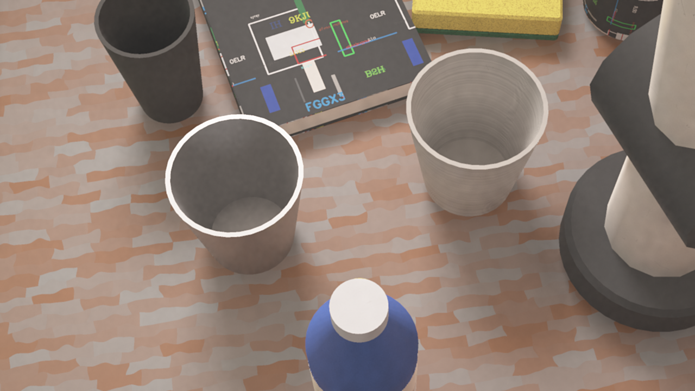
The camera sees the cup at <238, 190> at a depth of 0.776 meters.
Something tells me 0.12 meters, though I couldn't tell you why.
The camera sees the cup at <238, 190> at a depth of 0.776 meters.
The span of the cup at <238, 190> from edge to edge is 0.087 meters.
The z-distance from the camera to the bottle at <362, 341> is 0.557 meters.
